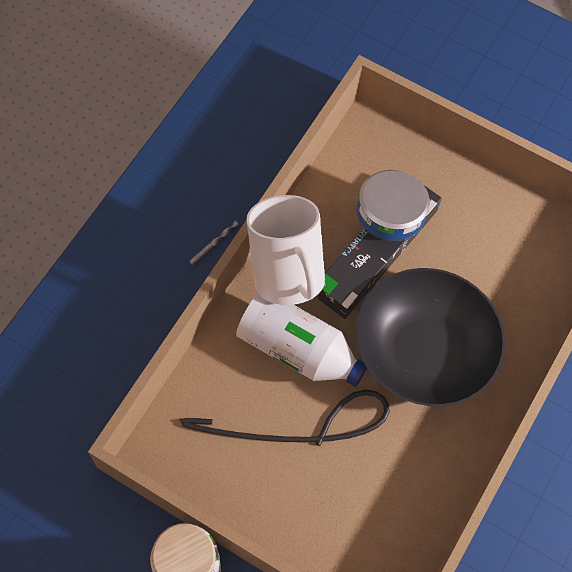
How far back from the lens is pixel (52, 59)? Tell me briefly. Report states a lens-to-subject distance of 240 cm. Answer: Using the given value, 240 cm.
